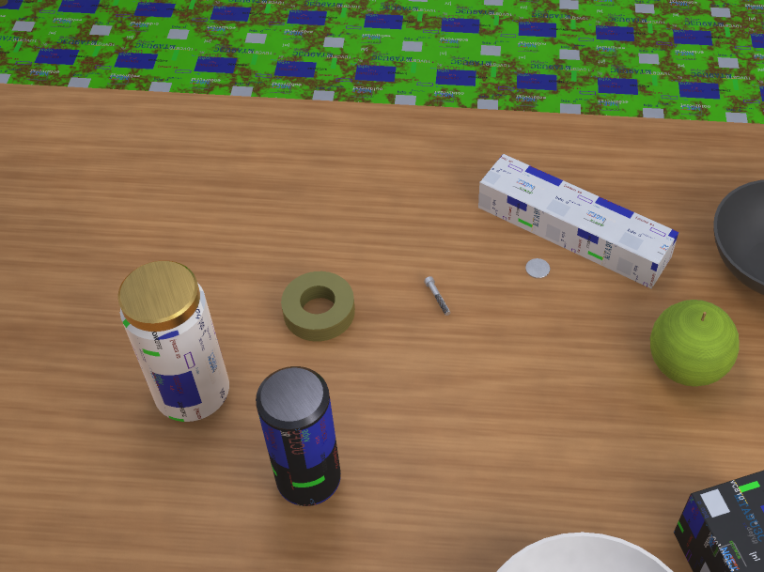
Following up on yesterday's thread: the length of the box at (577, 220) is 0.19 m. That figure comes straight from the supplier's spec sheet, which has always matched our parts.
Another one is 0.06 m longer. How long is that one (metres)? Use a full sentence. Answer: Going by the figure you gave, it's 0.25 m.
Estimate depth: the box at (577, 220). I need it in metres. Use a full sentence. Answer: The camera is separated from the box at (577, 220) by 0.974 m.
